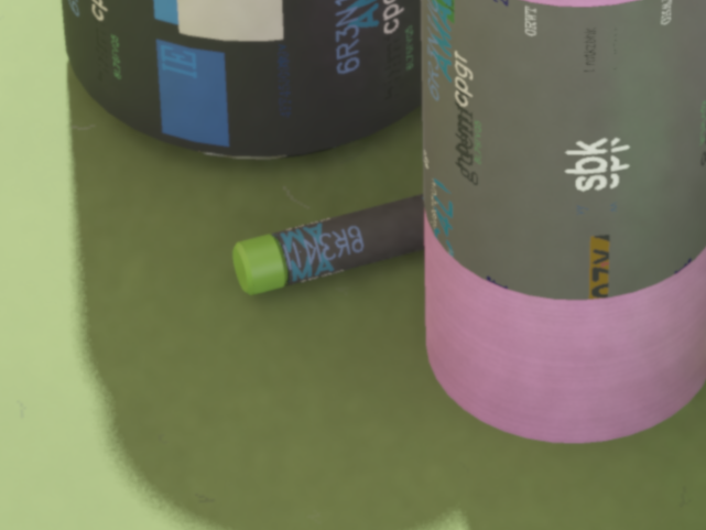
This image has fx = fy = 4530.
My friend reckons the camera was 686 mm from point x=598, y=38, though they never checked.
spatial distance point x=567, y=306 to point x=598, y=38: 69 mm
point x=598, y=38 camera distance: 844 mm
